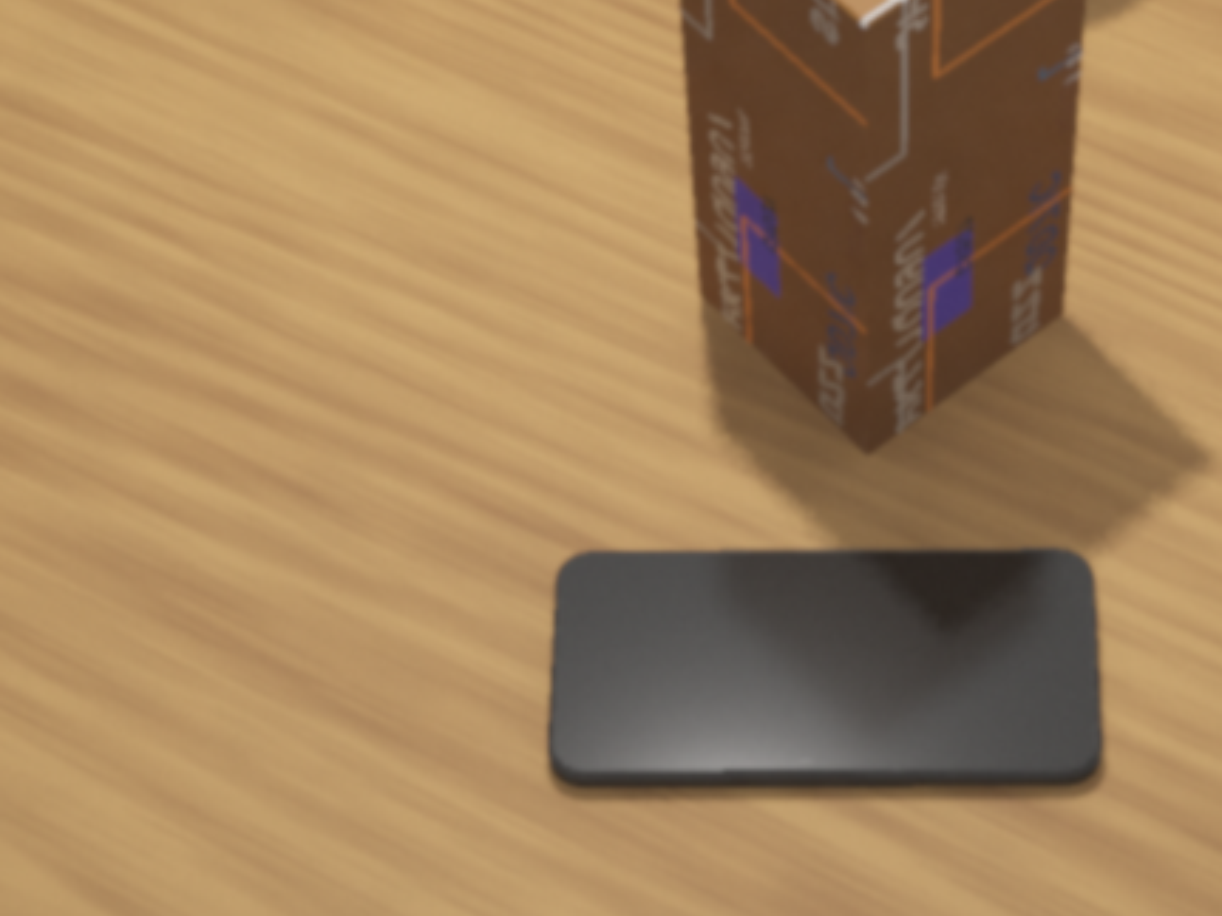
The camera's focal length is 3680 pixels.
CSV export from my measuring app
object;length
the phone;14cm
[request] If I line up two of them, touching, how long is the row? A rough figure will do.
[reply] 28cm.
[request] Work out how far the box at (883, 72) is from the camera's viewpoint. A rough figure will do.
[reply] Approx. 86cm.
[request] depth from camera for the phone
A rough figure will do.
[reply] Approx. 94cm.
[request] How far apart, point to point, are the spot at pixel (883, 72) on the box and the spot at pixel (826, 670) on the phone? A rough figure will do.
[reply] Approx. 17cm.
